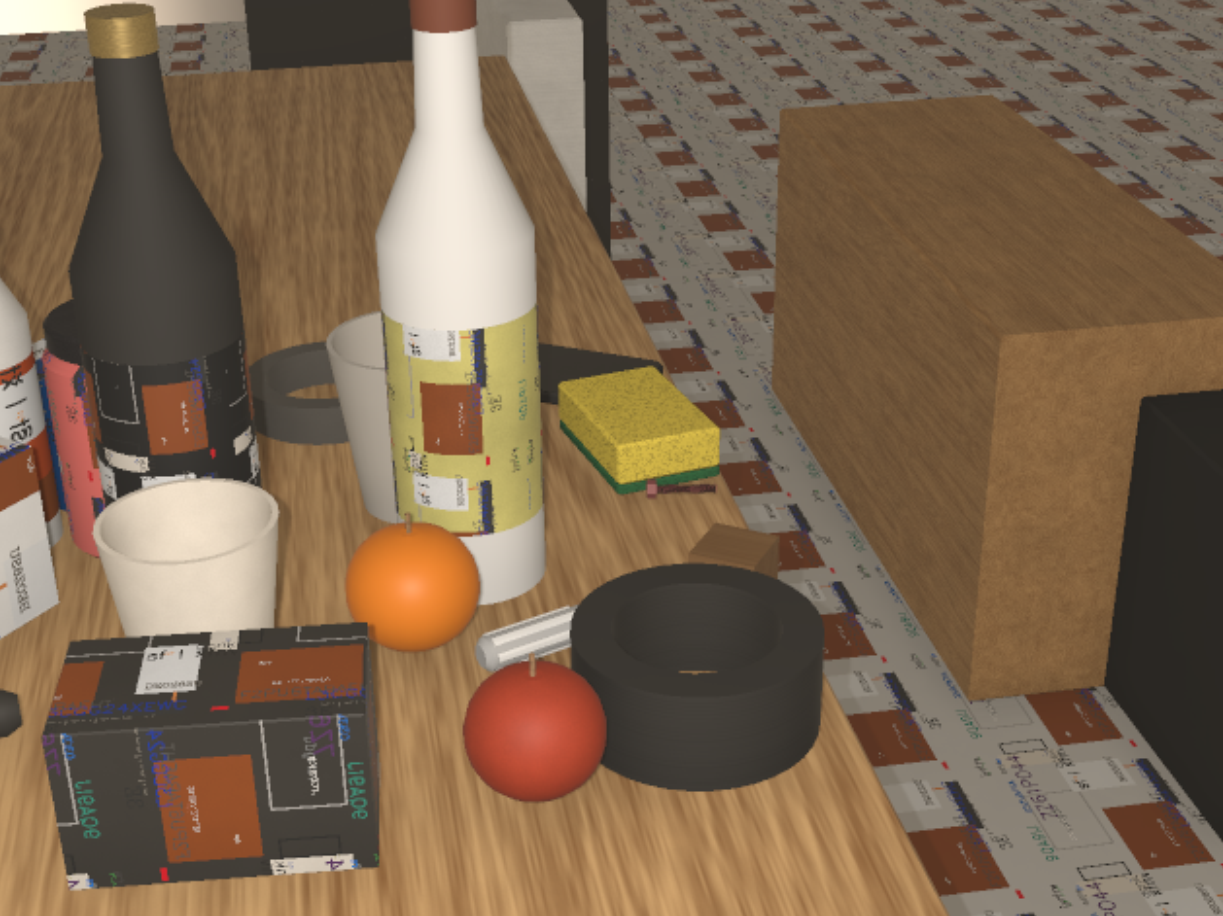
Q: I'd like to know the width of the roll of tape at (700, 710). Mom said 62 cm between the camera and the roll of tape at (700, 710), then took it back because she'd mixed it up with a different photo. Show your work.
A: Depth ≈ 78.5 cm
Opposite edges: (584, 677), (821, 677)
Apparent span = 821 - 584 = 237 px
Focal length ≈ 1830 px
True span = depth × apparent span / focal length = 78.5 × 237 / 1830 = 10.2 cm
